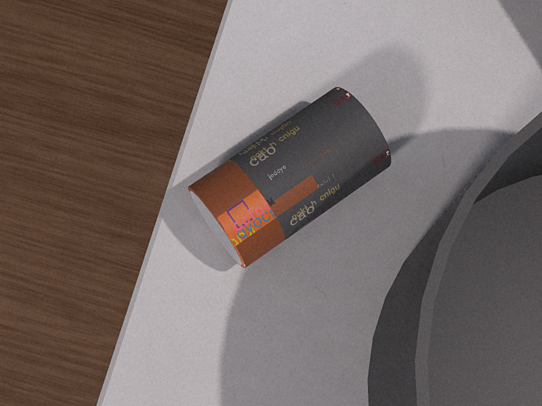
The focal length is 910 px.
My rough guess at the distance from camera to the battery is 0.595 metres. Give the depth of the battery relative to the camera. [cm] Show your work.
Physical size ≈ 3.2 cm
Edges: (265, 134), (320, 215)
Apparent size = √((320 − 265)² + (215 − 134)²) = 98 px
Depth = focal length × physical size / apparent size = 910 × 3.2 / 98 = 29.7 cm
